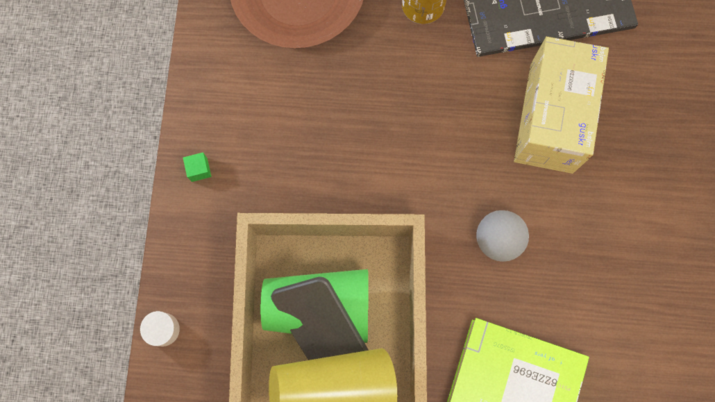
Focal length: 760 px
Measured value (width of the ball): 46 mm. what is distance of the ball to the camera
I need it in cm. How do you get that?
Real size = 4.6 cm, as given
Edges: (484, 253), (520, 218)
Apparent size = √((520 - 484)² + (253 - 218)²) = 50 px
Depth = focal length × real size / apparent size = 760 × 4.6 / 50 = 69.9 cm
